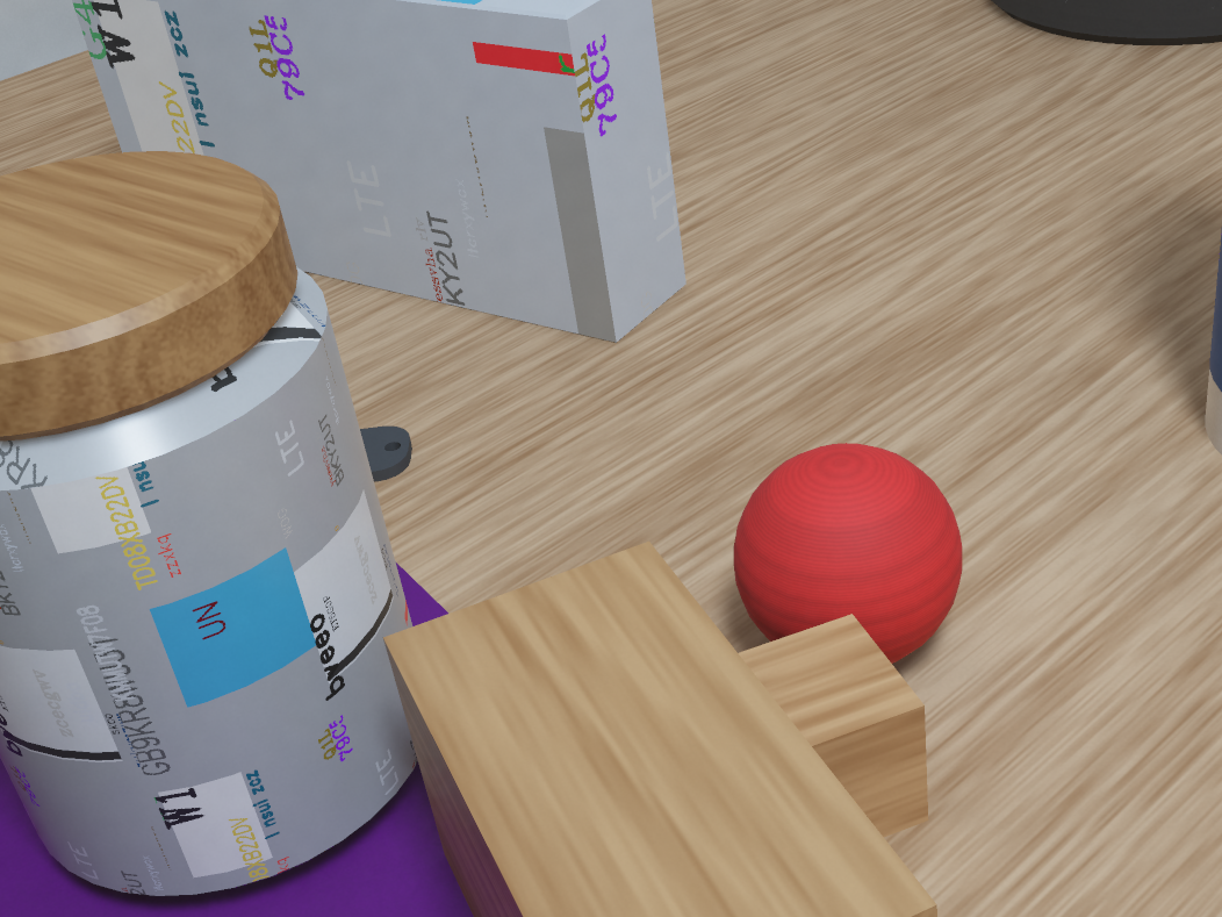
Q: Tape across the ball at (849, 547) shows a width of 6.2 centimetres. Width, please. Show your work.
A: Actual size ≈ 6.2 cm (as stated)
So the width is 6.2 cm.
